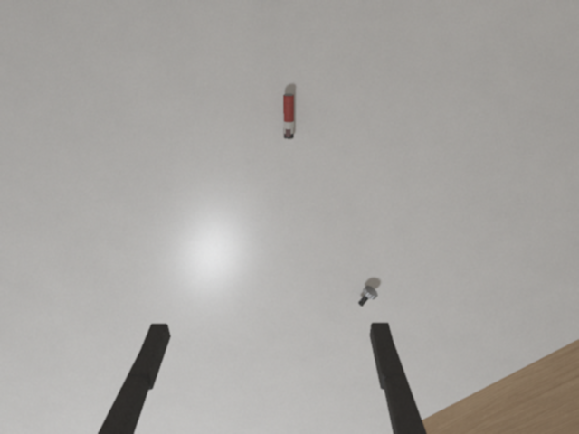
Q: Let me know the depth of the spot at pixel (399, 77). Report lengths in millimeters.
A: 379 mm
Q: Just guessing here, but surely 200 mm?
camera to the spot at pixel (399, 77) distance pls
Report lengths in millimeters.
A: 379 mm
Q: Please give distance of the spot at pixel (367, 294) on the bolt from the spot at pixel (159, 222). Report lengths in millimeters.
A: 267 mm
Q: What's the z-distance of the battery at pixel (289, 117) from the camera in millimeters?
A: 388 mm
